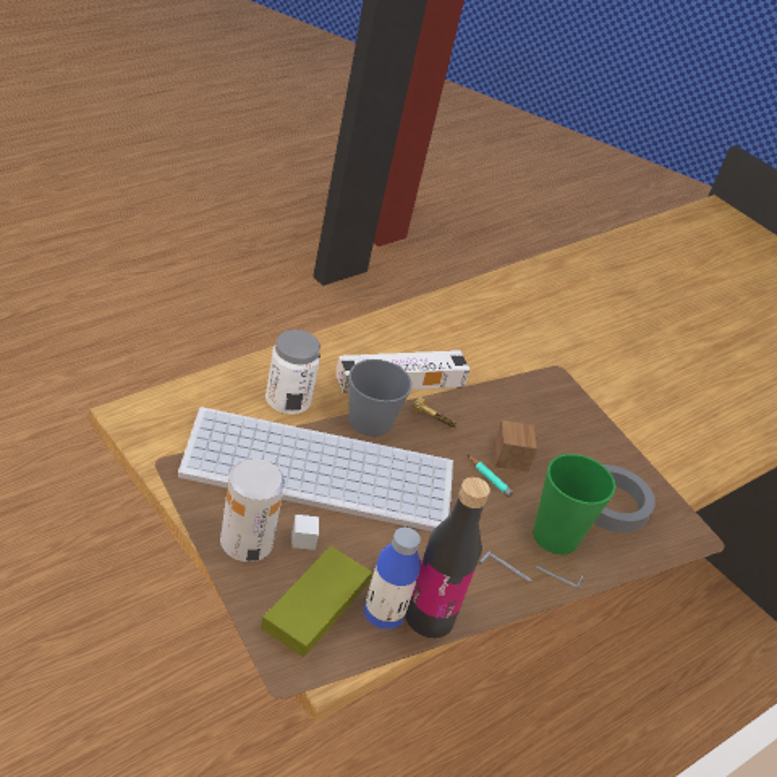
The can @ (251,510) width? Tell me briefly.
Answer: About 0.06 meters.
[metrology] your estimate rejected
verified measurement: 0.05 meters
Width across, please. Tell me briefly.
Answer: 0.05 meters
